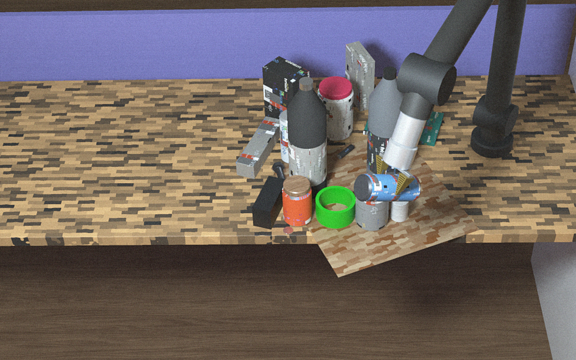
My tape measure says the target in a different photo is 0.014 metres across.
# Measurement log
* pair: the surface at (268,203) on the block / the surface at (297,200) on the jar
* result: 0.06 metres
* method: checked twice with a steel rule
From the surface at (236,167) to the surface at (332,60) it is 0.45 metres.
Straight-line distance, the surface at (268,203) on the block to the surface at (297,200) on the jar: 0.06 metres.
